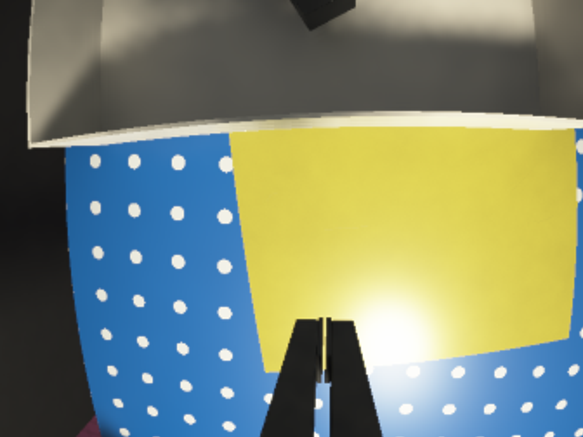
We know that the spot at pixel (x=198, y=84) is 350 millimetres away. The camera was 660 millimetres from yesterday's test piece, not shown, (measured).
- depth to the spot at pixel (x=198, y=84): 350 millimetres
